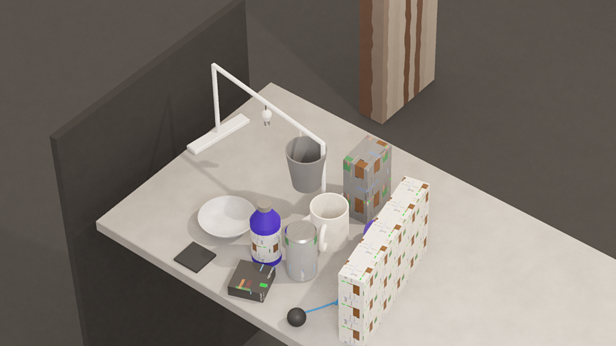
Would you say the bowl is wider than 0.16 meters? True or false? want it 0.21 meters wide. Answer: false
